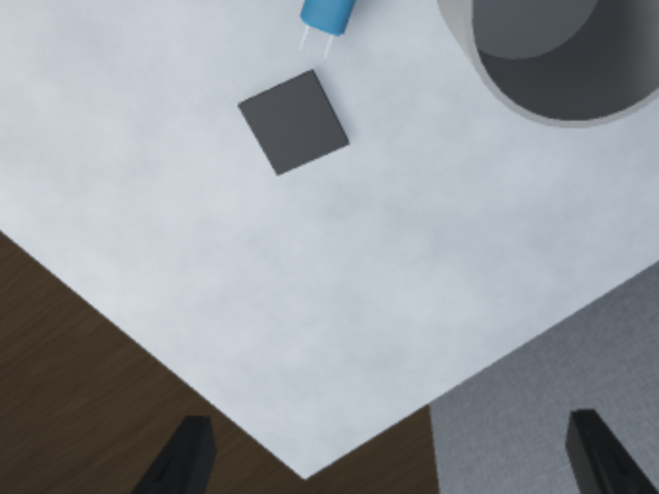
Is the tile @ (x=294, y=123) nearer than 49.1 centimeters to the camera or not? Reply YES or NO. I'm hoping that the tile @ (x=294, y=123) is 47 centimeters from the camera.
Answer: YES
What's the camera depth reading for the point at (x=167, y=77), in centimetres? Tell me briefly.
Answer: Estimated at 35.3 centimeters.
